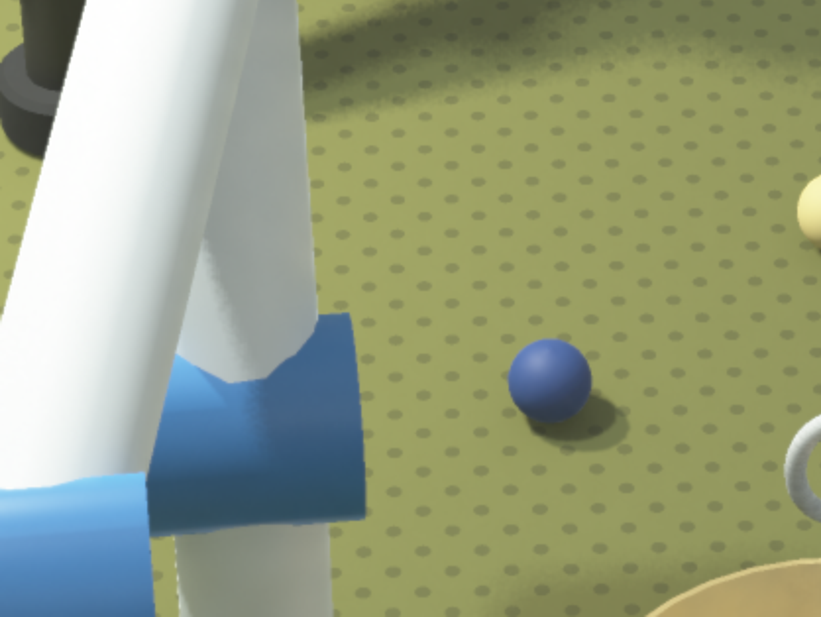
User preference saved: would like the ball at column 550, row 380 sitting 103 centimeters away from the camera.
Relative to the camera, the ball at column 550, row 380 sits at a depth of 221 centimeters.
